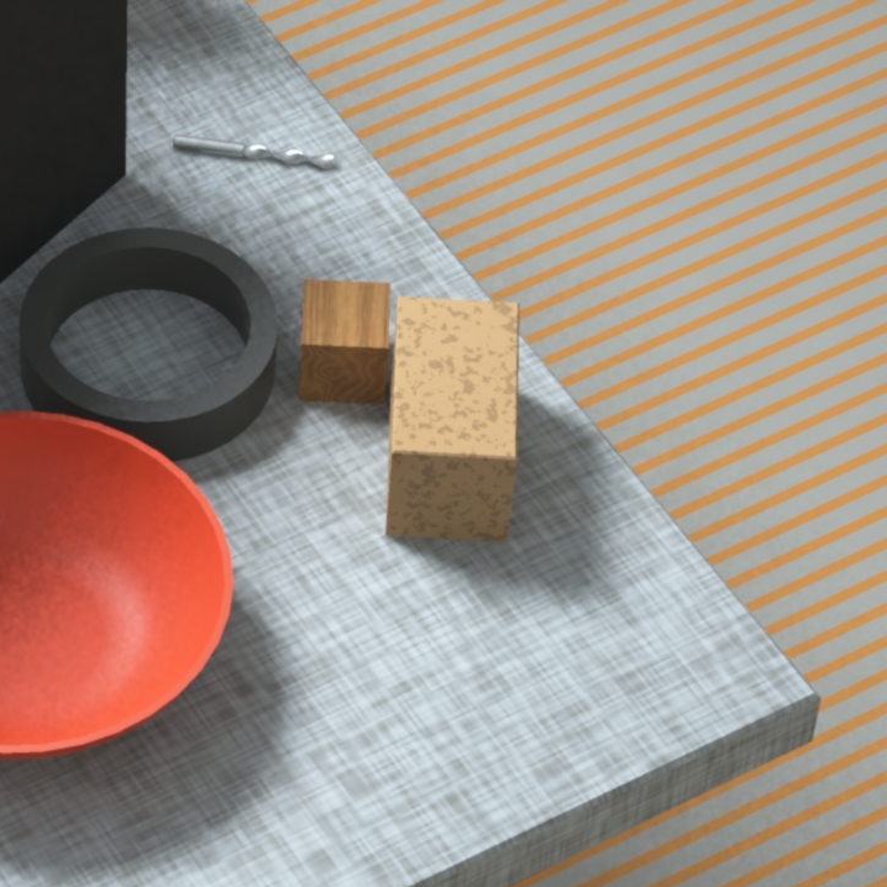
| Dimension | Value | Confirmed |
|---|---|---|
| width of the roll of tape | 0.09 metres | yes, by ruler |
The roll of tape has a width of 0.09 metres.
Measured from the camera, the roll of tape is 1.62 metres away.
